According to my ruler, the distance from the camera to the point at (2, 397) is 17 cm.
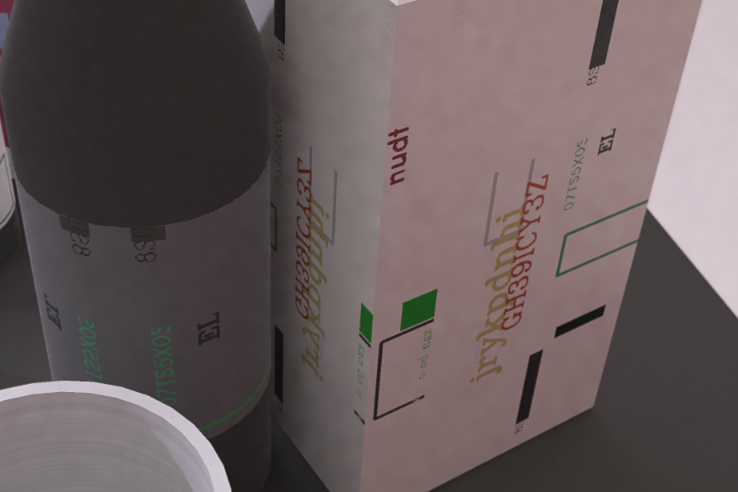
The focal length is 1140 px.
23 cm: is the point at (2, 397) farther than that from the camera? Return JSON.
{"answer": false}
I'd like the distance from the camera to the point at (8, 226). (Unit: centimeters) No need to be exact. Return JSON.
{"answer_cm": 30}
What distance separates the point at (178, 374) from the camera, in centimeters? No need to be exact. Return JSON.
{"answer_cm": 21}
